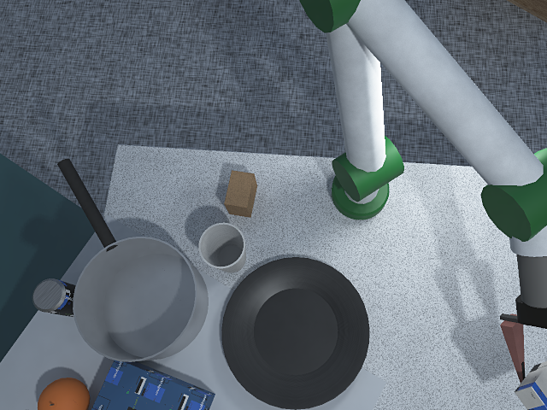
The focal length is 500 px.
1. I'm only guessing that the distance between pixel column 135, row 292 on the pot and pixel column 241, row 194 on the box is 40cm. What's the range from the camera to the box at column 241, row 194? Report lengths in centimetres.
About 90.5cm
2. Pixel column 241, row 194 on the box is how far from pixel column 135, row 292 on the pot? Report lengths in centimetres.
About 26.6cm
